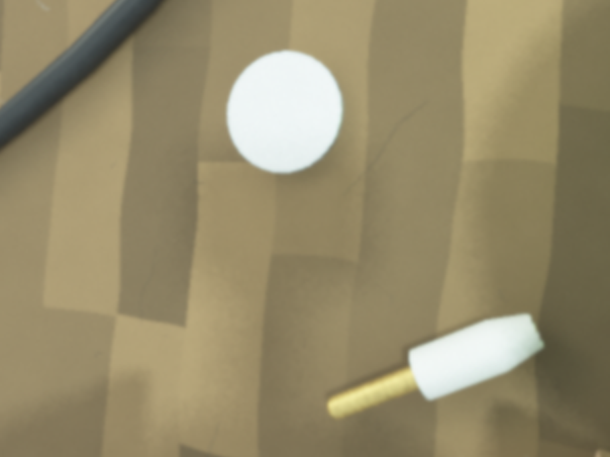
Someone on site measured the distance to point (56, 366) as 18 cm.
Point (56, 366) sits 18 cm from the camera.
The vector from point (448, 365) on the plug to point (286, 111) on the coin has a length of 7 cm.
